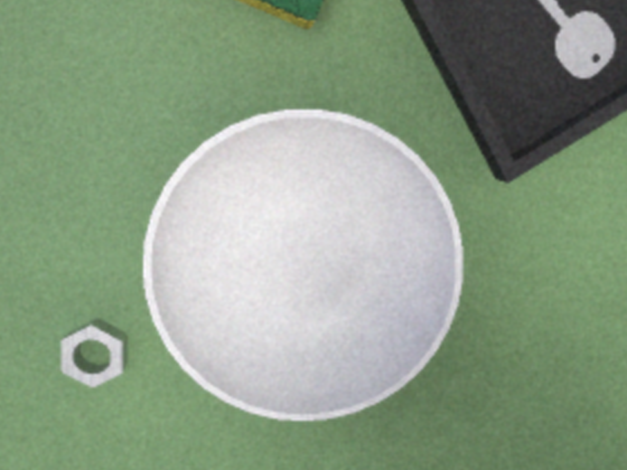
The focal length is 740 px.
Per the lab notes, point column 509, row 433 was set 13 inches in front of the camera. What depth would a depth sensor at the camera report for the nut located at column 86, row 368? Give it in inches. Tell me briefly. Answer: The depth is 12.1 inches.
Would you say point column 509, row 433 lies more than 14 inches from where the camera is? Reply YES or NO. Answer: NO.
